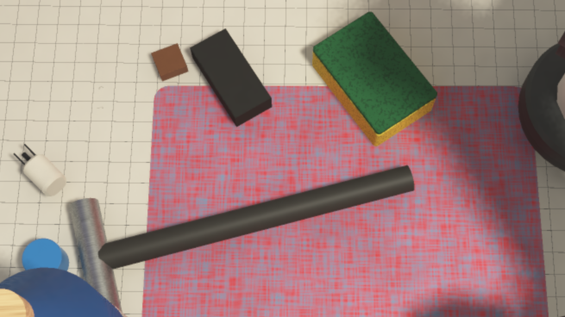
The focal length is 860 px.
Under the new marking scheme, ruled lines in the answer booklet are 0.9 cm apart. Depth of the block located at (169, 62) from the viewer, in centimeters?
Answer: about 83.6 centimetres
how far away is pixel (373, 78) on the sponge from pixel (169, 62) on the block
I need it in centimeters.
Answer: about 19.8 centimetres
